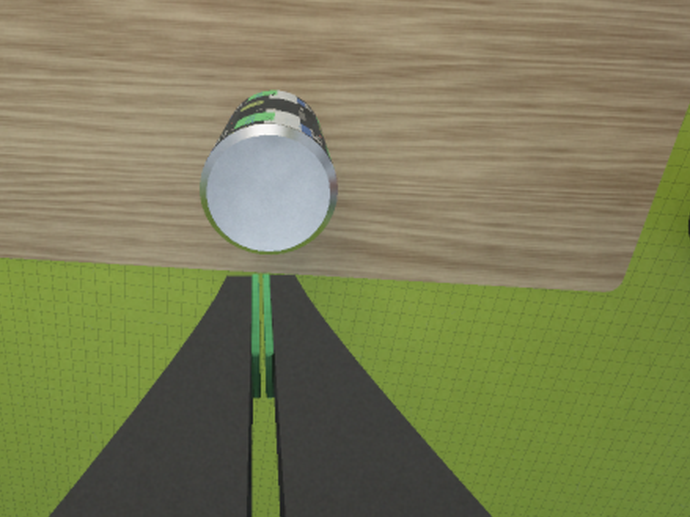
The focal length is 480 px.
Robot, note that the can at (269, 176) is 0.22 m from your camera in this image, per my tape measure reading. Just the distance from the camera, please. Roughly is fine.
0.22 m, going by the figure you gave.
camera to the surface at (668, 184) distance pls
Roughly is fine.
The camera is 0.39 m from the surface at (668, 184).
